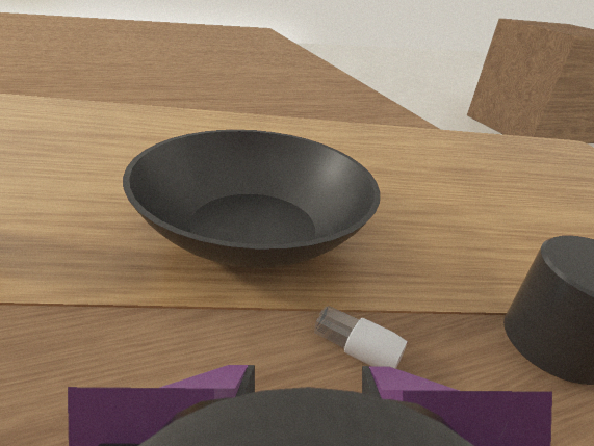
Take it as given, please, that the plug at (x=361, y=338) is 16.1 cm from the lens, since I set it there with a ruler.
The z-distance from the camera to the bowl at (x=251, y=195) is 25.6 cm.
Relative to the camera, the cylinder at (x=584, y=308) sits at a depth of 14.9 cm.
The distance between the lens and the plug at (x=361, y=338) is 16.1 cm.
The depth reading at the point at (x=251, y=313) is 18.1 cm.
